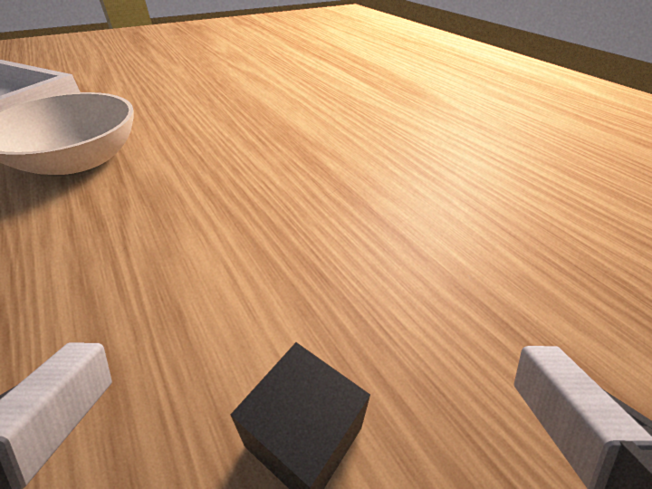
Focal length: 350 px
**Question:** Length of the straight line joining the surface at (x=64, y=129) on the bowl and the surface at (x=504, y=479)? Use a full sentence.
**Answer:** Measured point to point, the surface at (x=64, y=129) on the bowl and the surface at (x=504, y=479) are 35.6 centimetres apart.

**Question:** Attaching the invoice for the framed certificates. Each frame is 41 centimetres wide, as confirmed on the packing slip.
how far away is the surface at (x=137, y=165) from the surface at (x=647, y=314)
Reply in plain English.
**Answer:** Straight-line distance, the surface at (x=647, y=314) to the surface at (x=137, y=165): 32.5 centimetres.

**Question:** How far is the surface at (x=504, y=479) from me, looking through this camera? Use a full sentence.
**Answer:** Measured from the camera, the surface at (x=504, y=479) is 12 centimetres away.

